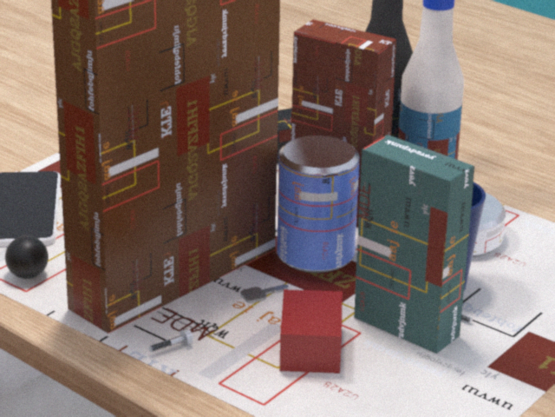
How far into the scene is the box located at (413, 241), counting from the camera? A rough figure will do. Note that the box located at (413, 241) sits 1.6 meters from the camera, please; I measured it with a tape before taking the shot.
1.6 meters.

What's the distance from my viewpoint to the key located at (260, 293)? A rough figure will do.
~1.7 meters.

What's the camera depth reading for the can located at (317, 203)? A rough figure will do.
~1.7 meters.

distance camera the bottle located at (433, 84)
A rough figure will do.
~1.8 meters.

